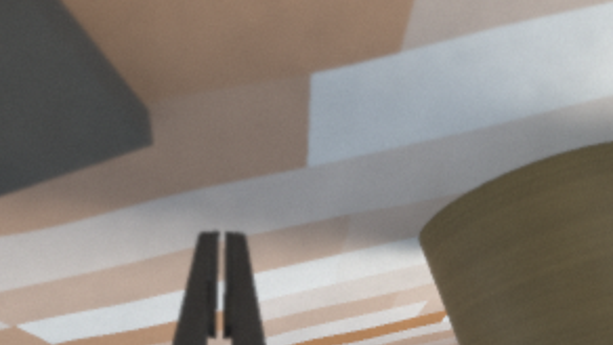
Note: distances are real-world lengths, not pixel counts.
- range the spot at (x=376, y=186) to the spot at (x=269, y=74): 6 cm.
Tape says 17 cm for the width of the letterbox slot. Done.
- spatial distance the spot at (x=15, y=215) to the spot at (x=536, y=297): 12 cm.
